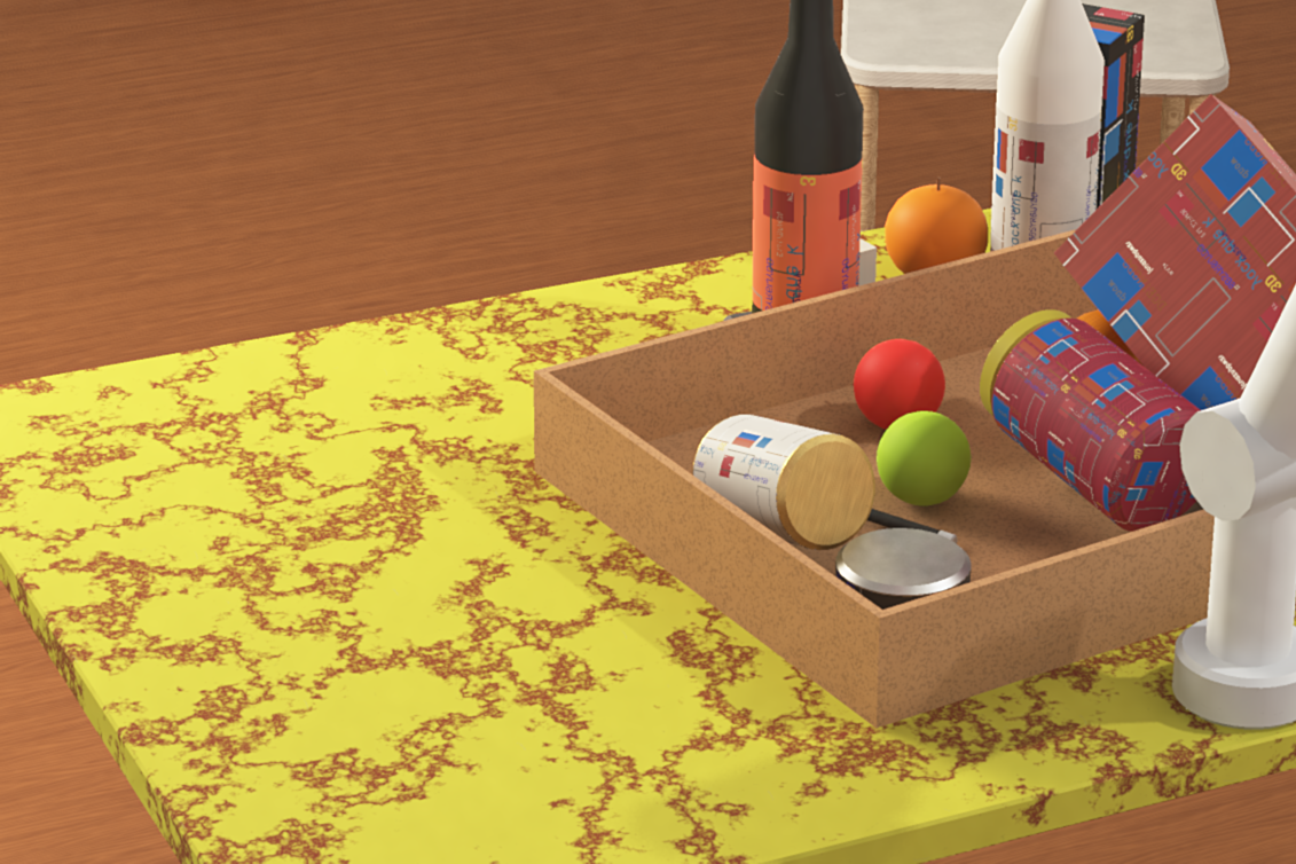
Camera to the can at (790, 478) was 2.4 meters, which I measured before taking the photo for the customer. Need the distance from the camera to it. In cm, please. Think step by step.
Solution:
Depth = 240.0 cm (given)
So the depth is 240.0 cm.
